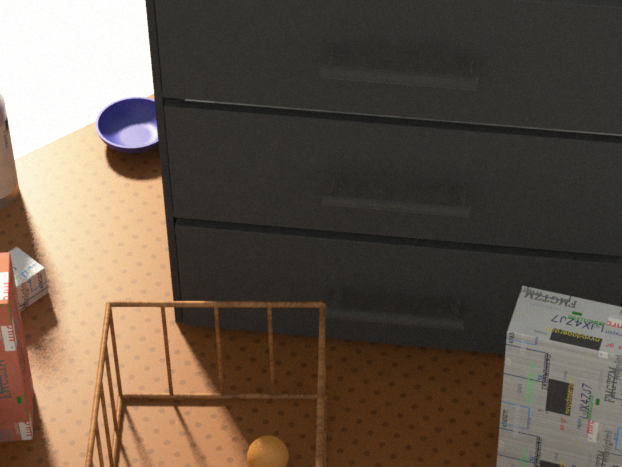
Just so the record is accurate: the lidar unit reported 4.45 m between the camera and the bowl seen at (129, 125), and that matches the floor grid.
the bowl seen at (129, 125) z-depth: 4.45 m.
